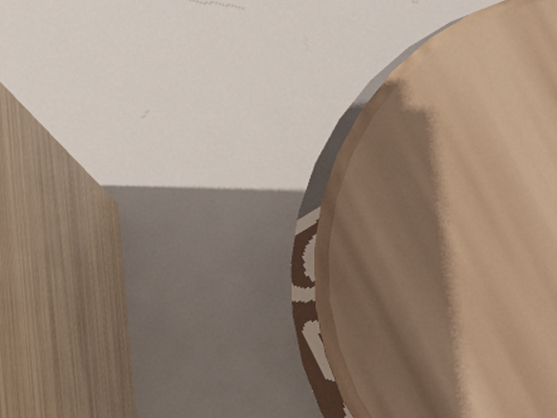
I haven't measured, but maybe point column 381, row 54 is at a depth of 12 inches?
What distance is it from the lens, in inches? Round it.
about 14 inches
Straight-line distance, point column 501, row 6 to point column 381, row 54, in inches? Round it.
about 5 inches
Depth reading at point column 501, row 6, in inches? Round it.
about 9 inches
